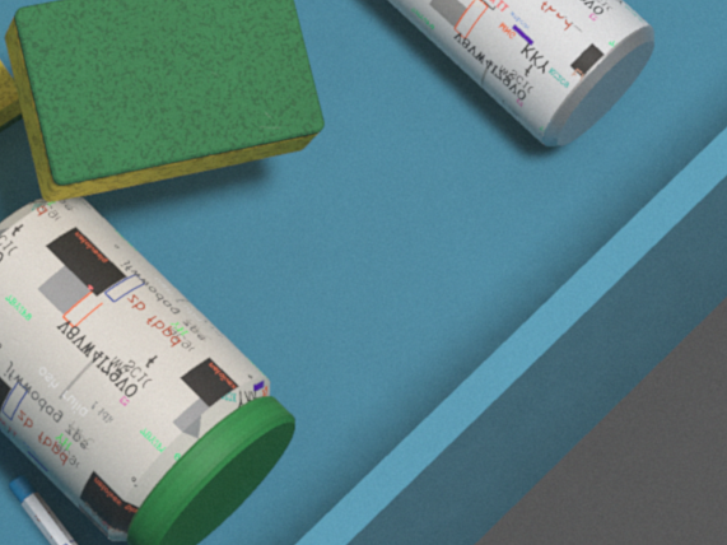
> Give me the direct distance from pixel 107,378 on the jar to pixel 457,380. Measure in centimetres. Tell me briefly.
Around 17cm, point to point.
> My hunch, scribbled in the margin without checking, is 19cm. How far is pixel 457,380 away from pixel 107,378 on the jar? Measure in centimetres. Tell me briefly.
Straight line: 17cm.
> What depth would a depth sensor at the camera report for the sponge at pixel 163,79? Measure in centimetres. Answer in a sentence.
It's roughly 129cm from the lens.
